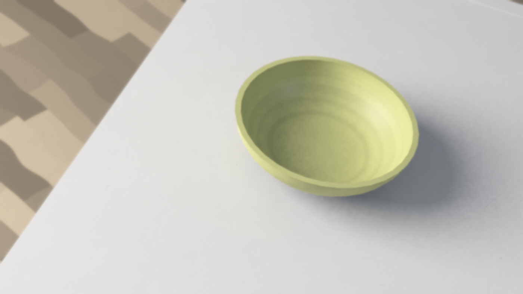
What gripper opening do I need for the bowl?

9.3 centimetres.

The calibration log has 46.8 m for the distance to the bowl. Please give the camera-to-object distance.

That 46.8 m doesn't fit this picture. I'd estimate 46.8 centimetres.

